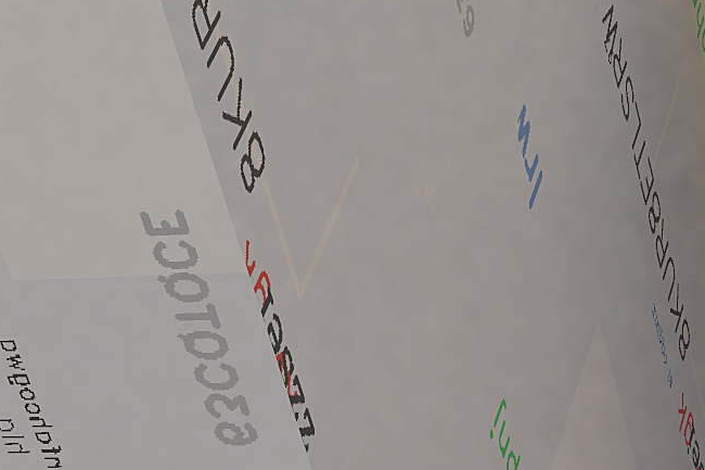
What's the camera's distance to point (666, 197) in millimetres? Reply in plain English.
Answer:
The range from the camera to point (666, 197) is 481 mm.
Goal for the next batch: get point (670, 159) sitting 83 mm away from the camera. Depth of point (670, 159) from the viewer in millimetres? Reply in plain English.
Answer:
Point (670, 159) is at a depth of 484 mm.
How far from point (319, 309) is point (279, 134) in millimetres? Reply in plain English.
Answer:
The 3D distance between point (279, 134) and point (319, 309) comes to 21 mm.
